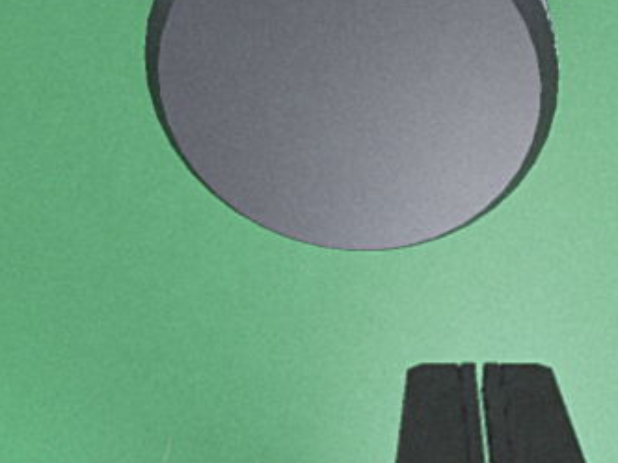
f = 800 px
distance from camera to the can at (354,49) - 15 cm
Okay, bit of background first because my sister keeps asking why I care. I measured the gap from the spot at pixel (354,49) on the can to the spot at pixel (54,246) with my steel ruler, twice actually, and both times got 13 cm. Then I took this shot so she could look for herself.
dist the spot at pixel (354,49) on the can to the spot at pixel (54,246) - 13 cm
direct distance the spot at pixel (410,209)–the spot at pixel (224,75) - 5 cm
